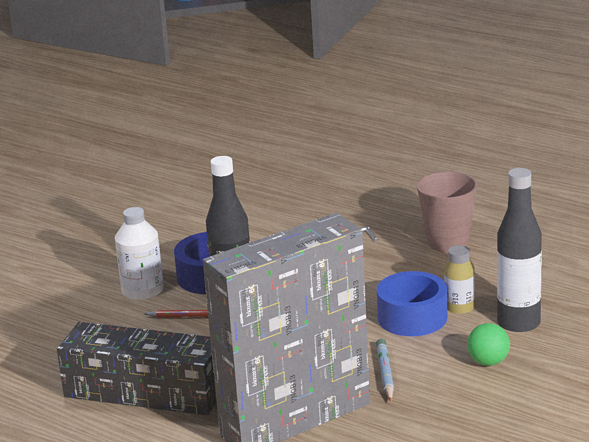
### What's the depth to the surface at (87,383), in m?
approximately 2.12m

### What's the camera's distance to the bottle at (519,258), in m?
approximately 2.17m

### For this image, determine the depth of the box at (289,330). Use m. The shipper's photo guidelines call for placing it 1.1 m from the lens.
approximately 1.96m

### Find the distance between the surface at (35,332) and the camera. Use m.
approximately 2.3m

